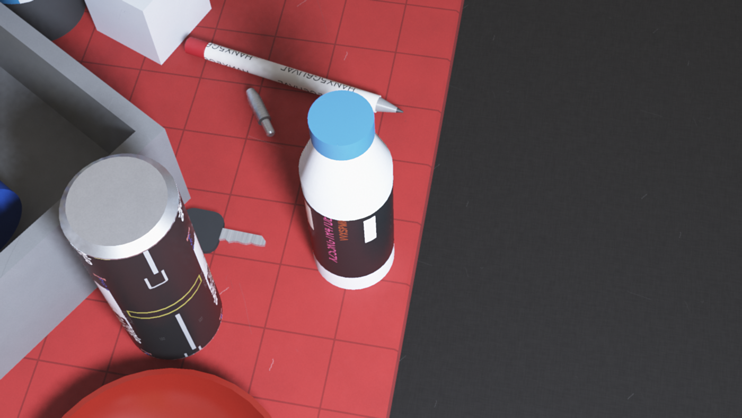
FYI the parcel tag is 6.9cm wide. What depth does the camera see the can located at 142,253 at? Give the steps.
Actual size ≈ 5.2 cm
Edge pixels: (98, 287), (192, 226)
Size in pixels = √((192 − 98)² + (287 − 226)²) = 112 px
Focal length ≈ 1030 px
Distance from the camera = focal length × actual size / size in pixels = 1030 × 5.2 / 112 = 47.8 cm
